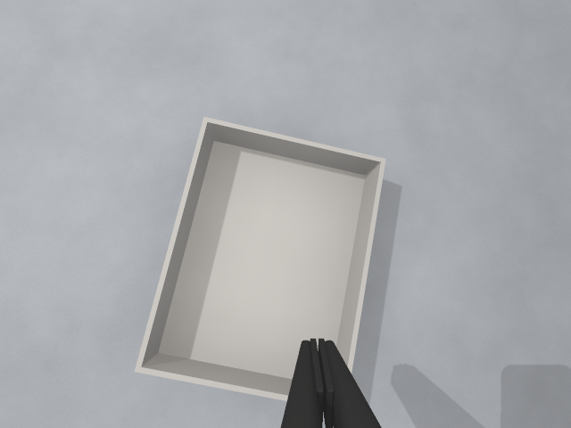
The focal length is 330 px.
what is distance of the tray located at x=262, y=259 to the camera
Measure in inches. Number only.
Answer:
7.5
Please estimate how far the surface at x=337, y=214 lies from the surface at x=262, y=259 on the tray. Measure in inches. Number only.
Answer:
2.1
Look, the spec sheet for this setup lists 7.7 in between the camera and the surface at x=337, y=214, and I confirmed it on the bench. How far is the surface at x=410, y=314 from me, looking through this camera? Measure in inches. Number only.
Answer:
7.6
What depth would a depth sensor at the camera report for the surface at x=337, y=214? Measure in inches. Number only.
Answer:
7.7
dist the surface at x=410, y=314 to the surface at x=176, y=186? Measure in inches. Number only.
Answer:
6.2
